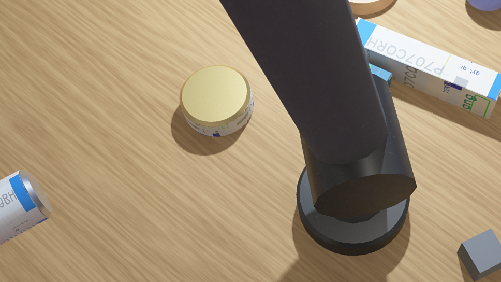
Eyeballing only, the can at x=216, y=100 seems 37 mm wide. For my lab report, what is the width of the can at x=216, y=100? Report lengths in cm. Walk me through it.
Distance from the camera ~ 75.8 cm
Edge pixels: (182, 112), (250, 89)
Span in the image = sqrt((250 - 182)**2 + (112 - 89)**2) = 72 px
Focal length ~ 640 px
Real span = distance from the camera * span in the image / focal length = 75.8 * 72 / 640 = 8.5 cm
